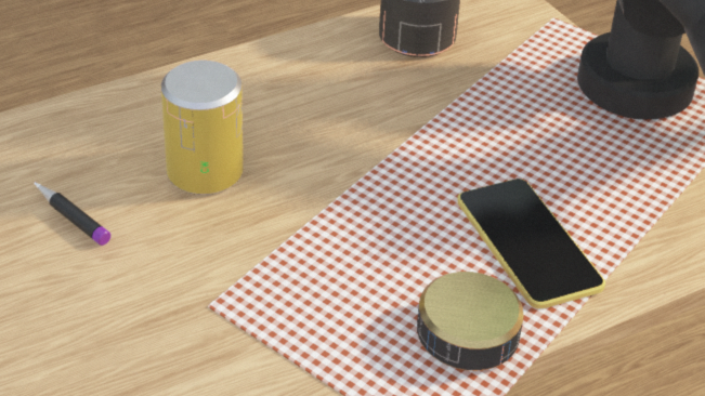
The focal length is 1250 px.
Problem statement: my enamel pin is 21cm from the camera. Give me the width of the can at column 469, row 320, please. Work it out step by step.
Distance ≈ 100.9 cm
Endpoints: (418, 312), (521, 329)
Apparent size = sqrt((521 - 418)^2 + (329 - 312)^2) = 104 px
Real size = distance * apparent size / focal length = 100.9 * 104 / 1250 = 8.4 cm
